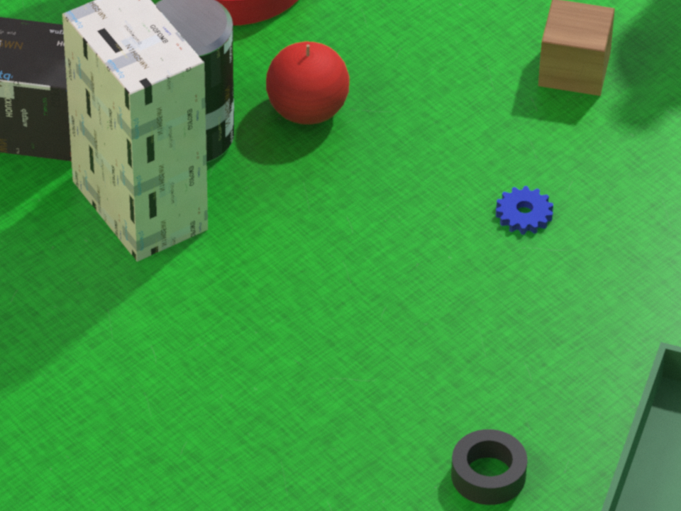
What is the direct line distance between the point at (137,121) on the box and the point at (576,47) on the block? About 0.38 meters.
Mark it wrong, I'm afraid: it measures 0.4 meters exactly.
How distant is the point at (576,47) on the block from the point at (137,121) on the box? 0.4 meters.
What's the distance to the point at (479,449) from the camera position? About 2.59 meters.
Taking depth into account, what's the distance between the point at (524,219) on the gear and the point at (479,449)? About 0.24 meters.
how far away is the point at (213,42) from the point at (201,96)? About 0.08 meters.
